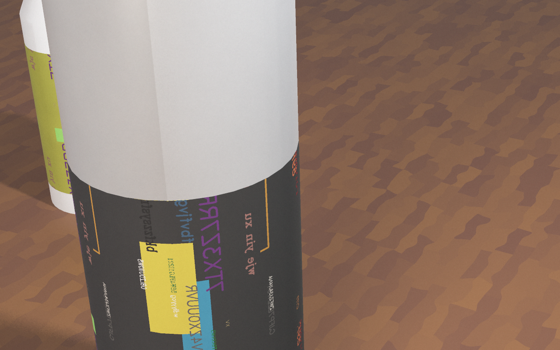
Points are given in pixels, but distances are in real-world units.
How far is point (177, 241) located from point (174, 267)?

1 centimeter.

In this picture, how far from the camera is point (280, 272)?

36 centimeters.

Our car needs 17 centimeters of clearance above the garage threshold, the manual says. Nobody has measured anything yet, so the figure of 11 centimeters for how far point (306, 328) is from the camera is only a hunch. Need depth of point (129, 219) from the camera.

33 centimeters.

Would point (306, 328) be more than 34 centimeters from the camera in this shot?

Yes.

